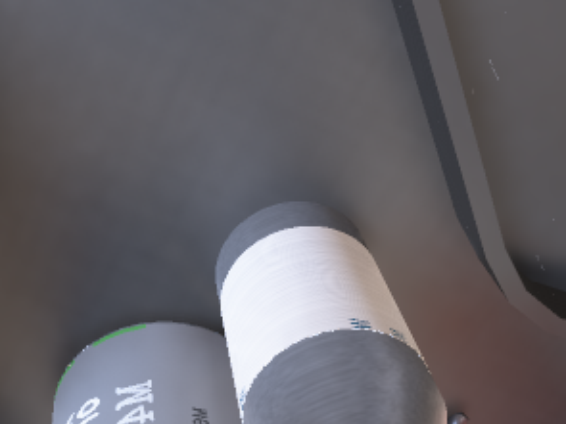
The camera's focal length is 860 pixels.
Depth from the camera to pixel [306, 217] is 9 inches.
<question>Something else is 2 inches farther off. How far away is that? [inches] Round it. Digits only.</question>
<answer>11</answer>
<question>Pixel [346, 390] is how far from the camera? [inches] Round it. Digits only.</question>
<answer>7</answer>
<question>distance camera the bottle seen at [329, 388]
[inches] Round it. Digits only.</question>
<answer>7</answer>
